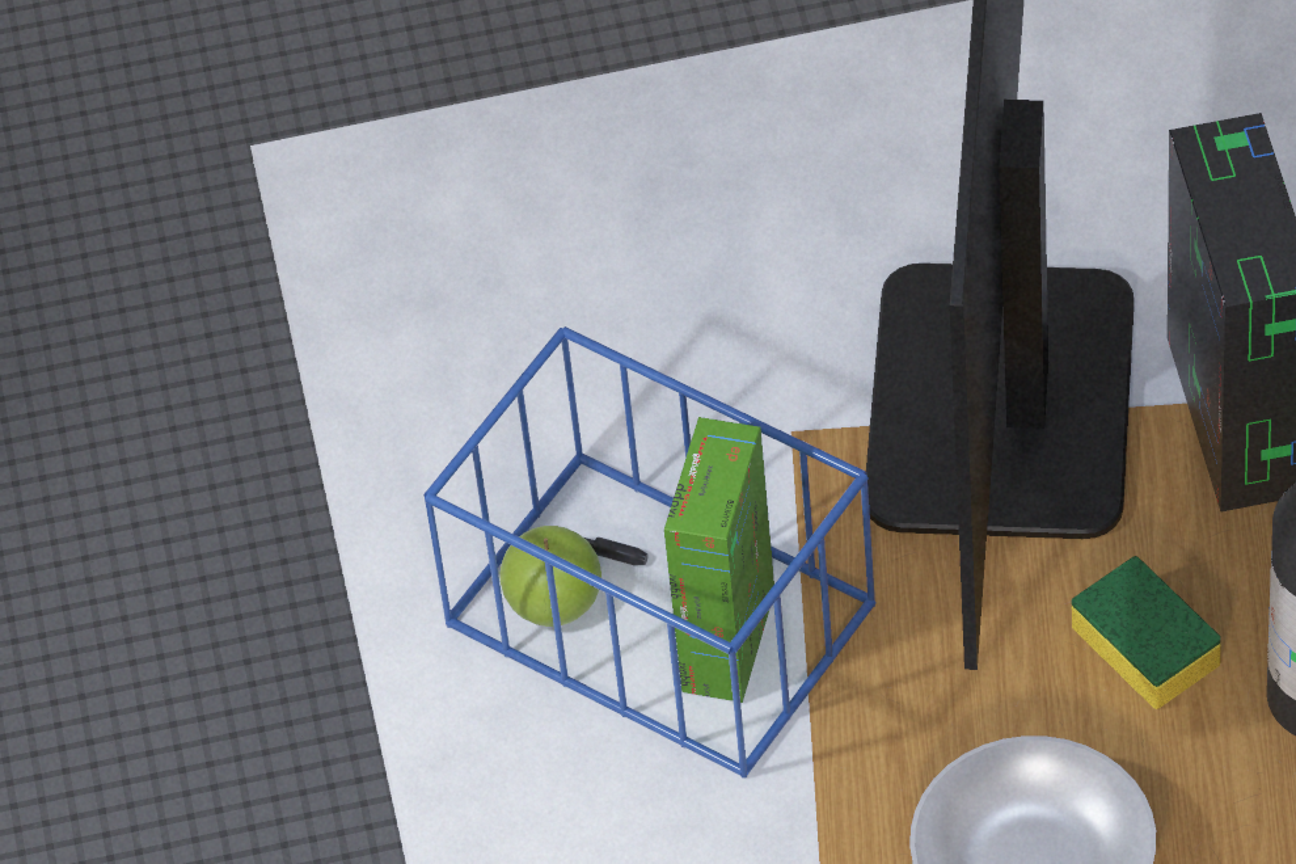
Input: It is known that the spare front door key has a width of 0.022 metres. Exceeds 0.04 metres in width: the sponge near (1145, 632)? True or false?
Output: true
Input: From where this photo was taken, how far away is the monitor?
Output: 3.59 metres
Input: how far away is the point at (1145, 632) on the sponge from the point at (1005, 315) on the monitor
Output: 0.22 metres
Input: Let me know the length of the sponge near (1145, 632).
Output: 0.09 metres
